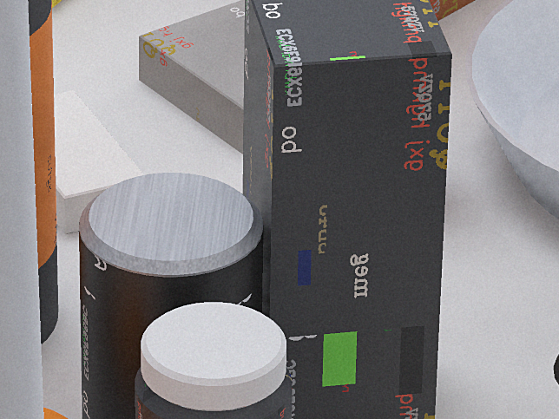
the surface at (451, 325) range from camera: 1.55 metres.
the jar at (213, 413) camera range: 1.33 metres.
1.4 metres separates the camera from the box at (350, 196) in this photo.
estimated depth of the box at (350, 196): 1.4 metres.
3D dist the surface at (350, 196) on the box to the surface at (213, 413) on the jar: 0.12 metres.
